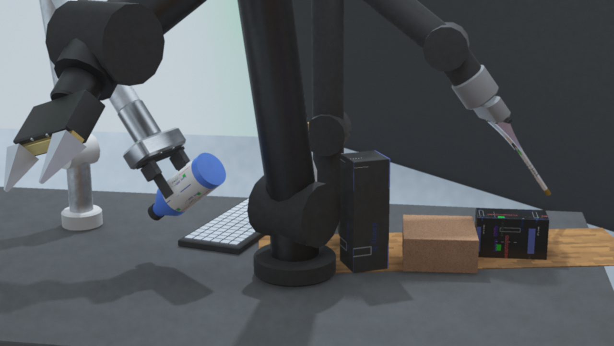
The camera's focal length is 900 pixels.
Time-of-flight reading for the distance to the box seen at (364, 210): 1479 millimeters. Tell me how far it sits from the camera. 1479 millimeters.
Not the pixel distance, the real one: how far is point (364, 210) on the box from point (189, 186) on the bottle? 290 millimeters.
